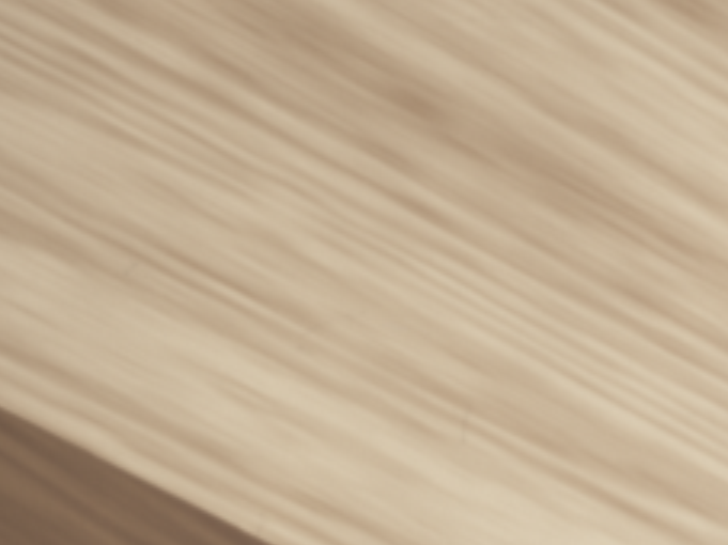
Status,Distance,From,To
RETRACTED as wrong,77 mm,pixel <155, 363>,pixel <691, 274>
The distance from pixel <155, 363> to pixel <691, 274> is 98 mm.
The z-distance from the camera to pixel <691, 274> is 230 mm.
